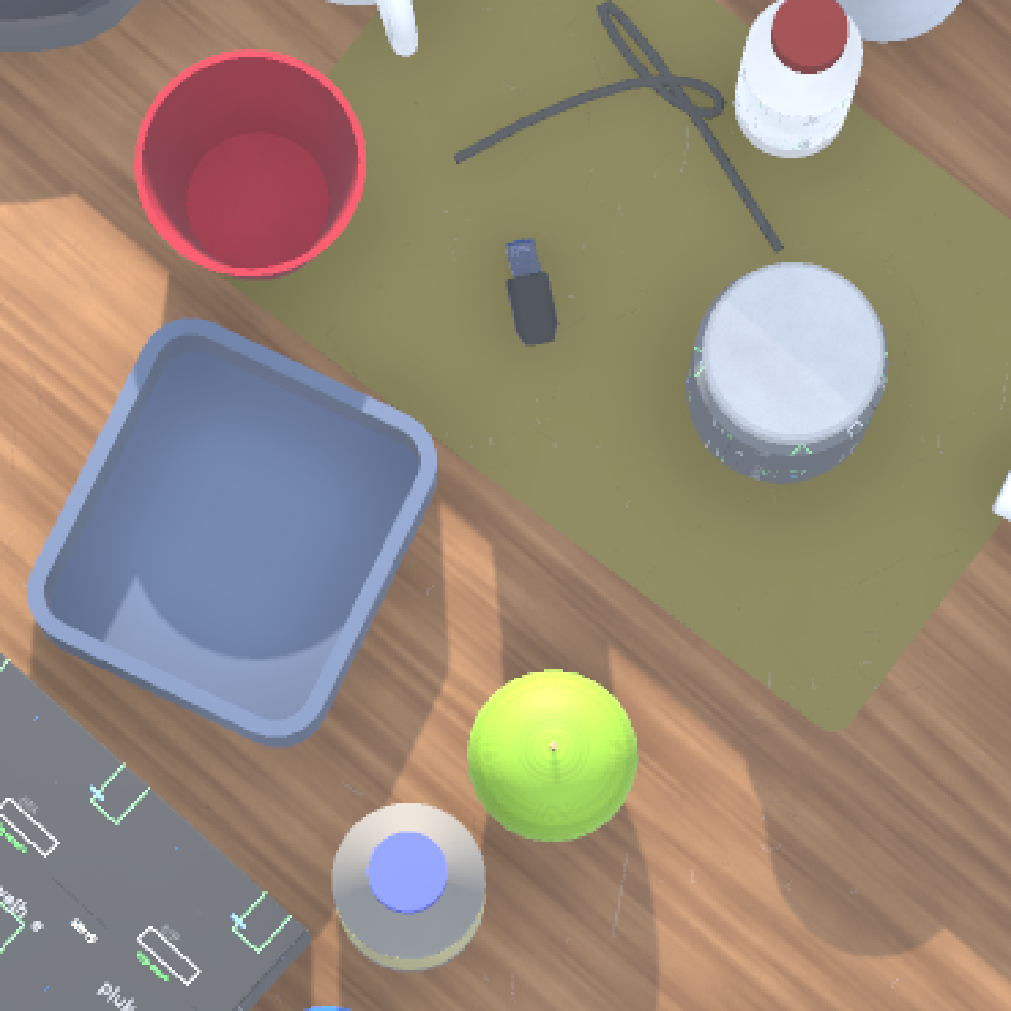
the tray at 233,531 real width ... 0.4 ft
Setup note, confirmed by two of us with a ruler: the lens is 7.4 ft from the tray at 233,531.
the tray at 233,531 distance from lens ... 7.4 ft
